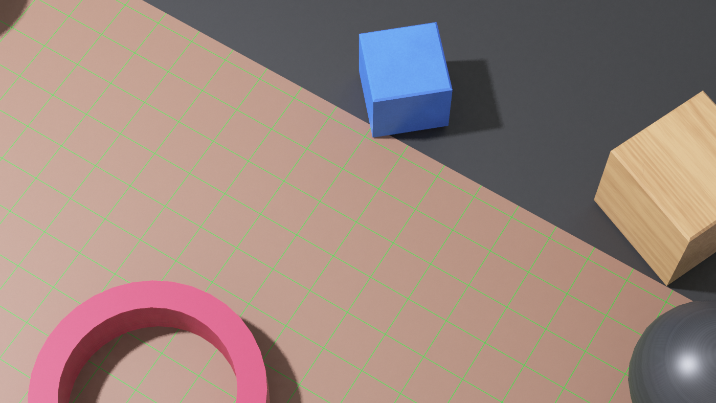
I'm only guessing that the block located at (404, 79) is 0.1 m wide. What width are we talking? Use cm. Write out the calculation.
Distance from the camera ≈ 68.0 cm
Edge pixels: (362, 86), (448, 72)
Apparent size = √((448 - 362)² + (86 - 72)²) = 87 px
Focal length ≈ 1470 px
Real size = distance from the camera × apparent size / focal length = 68.0 × 87 / 1470 = 4.0 cm
